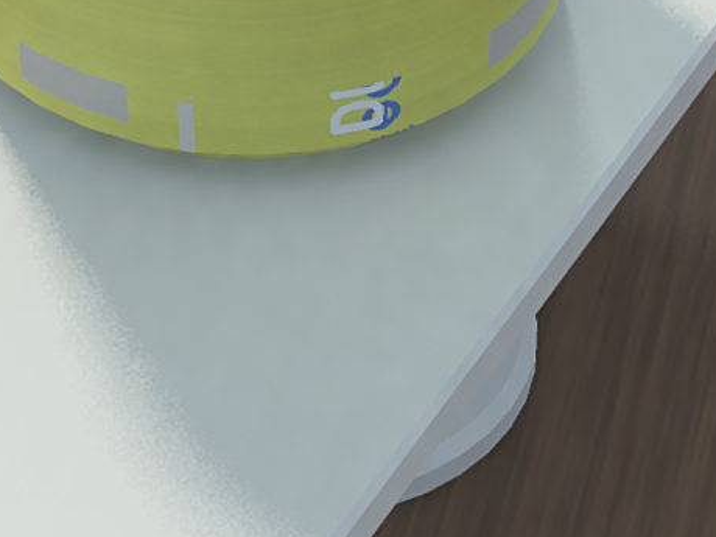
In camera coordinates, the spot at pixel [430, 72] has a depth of 14.5 inches.
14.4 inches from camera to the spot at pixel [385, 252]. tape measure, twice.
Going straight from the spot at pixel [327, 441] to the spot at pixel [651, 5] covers 3.6 inches.
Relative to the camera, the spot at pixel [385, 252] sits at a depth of 14.4 inches.
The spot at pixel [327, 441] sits 13.5 inches from the camera.
